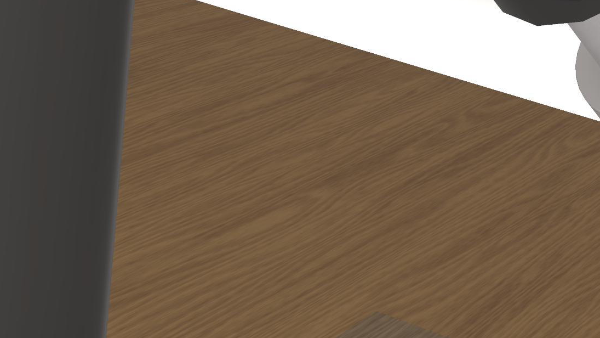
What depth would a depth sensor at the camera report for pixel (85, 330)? Close to 621 mm.
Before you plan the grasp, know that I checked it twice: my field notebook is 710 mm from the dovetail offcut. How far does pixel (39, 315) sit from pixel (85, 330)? Around 23 mm.
